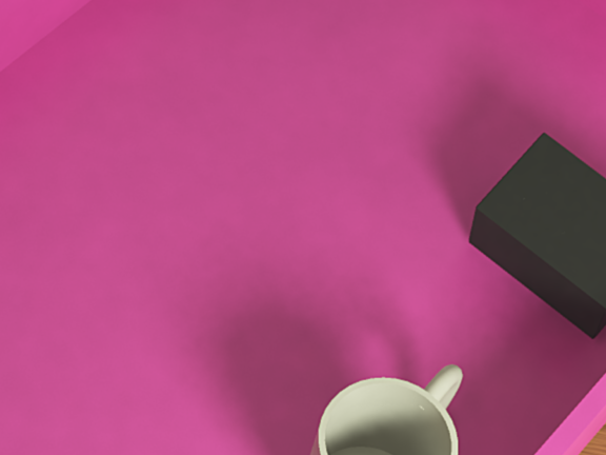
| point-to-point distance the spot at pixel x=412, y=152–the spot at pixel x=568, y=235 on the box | 4.8 in. |
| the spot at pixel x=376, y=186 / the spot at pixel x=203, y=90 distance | 4.6 in. |
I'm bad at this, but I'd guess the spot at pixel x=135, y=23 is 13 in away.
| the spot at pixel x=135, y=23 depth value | 43.5 in. |
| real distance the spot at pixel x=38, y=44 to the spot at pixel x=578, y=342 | 14 in. |
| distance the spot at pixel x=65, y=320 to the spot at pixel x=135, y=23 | 8 in. |
